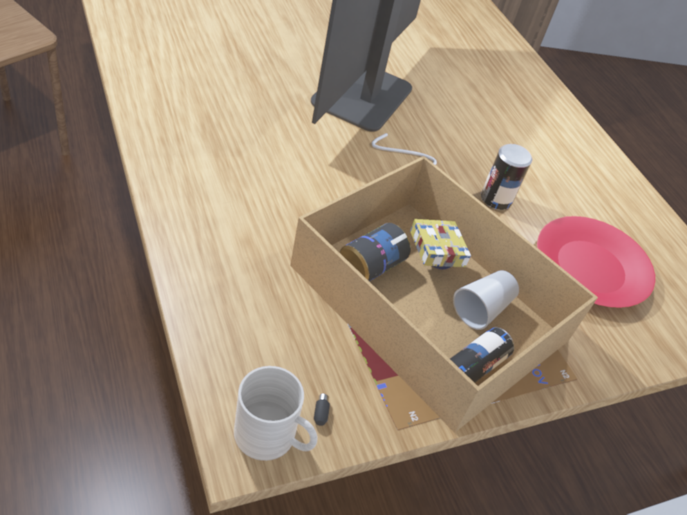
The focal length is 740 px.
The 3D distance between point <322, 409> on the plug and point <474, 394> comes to 22.1 cm.
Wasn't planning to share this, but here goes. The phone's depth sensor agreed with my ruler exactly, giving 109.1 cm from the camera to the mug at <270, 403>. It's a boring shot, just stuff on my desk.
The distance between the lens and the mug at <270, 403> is 109.1 cm.
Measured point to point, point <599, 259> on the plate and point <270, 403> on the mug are 72.1 cm apart.
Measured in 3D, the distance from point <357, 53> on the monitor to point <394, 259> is 46.5 cm.
